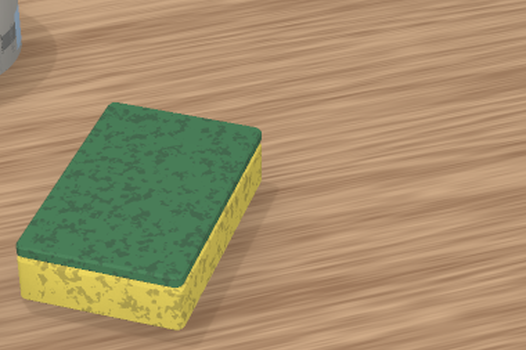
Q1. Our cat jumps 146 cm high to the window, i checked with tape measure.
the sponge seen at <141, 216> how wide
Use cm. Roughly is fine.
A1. I'd say 8 cm.

